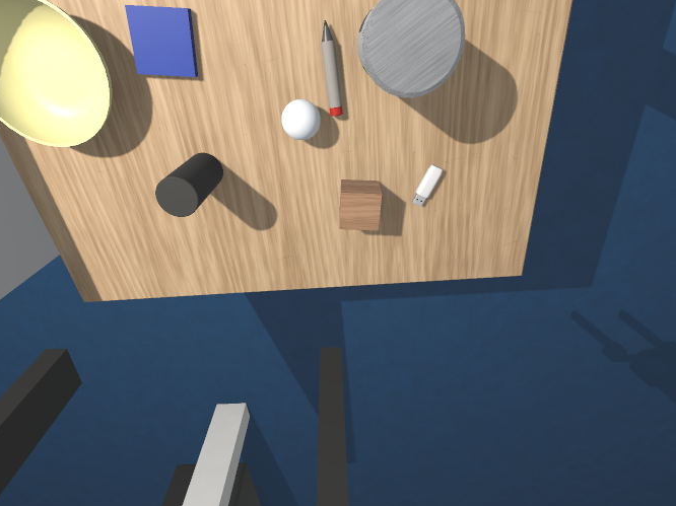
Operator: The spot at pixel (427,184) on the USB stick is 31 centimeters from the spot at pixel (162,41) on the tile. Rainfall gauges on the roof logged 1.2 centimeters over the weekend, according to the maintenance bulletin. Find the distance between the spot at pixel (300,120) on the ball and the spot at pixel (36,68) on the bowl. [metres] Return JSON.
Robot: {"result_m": 0.281}
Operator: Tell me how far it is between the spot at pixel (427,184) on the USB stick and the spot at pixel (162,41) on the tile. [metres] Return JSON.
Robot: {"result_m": 0.31}
